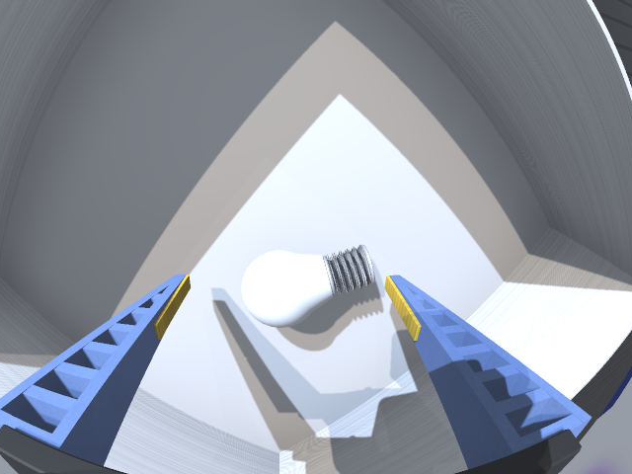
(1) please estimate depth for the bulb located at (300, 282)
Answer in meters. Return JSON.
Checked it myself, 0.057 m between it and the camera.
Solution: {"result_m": 0.057}
